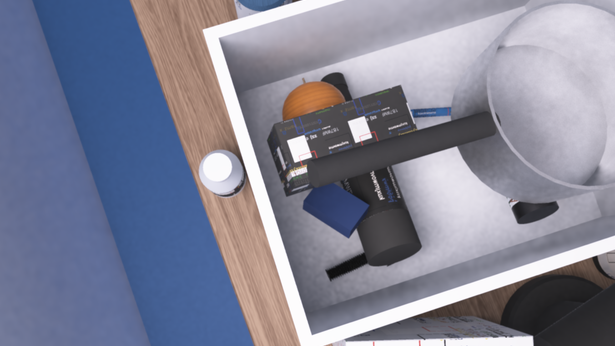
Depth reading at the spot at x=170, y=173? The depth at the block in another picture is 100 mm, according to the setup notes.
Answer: 1689 mm.
